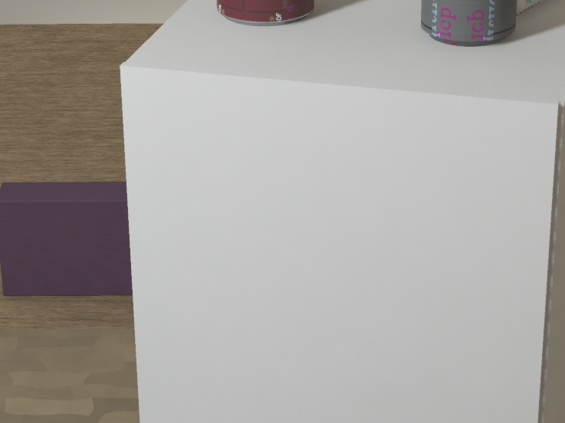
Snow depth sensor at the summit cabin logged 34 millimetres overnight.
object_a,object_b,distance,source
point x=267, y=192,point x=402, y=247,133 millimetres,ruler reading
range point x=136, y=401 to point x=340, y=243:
879 millimetres
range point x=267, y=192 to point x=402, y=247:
133 millimetres
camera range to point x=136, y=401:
2322 millimetres
